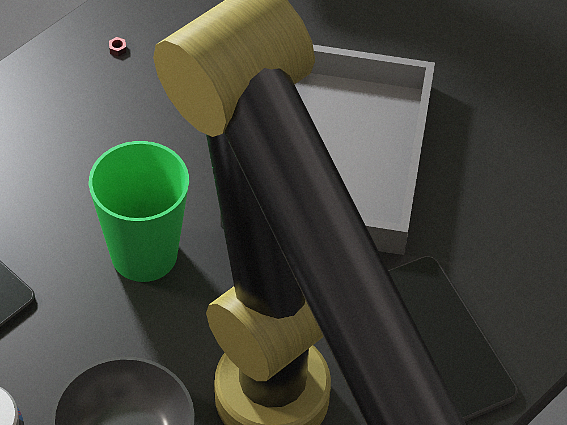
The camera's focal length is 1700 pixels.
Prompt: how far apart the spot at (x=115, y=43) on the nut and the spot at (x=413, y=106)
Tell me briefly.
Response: approx 0.299 metres

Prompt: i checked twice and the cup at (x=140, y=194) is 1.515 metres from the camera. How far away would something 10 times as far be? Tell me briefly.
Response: Going by the figure you gave, it's 15.15 metres.

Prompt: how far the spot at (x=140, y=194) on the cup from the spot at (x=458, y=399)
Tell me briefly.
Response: I get 0.333 metres.

